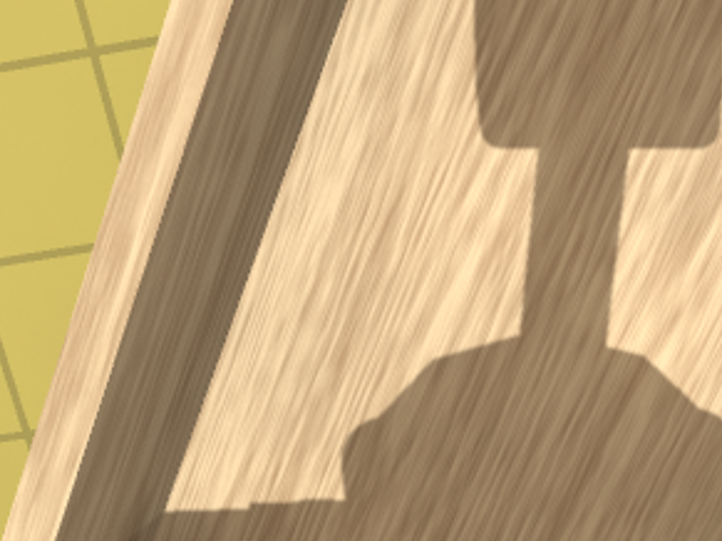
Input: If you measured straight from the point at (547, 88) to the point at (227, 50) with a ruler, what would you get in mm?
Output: approx. 59 millimetres
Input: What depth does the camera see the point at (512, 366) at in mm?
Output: approx. 175 millimetres
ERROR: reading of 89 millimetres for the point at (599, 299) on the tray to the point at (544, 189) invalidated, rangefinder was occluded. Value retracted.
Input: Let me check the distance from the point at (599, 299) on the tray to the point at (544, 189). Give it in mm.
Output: approx. 24 millimetres
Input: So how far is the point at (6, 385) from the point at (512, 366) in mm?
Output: approx. 107 millimetres
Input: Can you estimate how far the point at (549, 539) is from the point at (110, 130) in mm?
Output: approx. 120 millimetres
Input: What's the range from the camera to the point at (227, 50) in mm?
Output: approx. 138 millimetres
